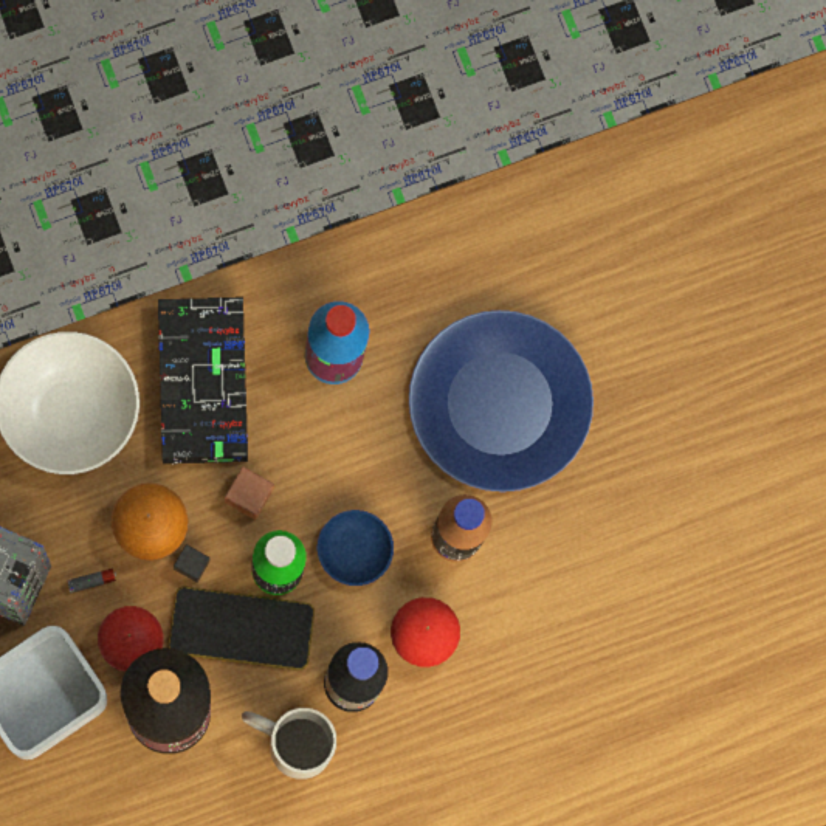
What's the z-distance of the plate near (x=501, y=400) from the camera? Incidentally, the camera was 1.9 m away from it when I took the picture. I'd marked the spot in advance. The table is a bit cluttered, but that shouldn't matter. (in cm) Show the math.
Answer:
Distance from the camera ≈ 190.0 cm, as given
Answer: 190.0 cm
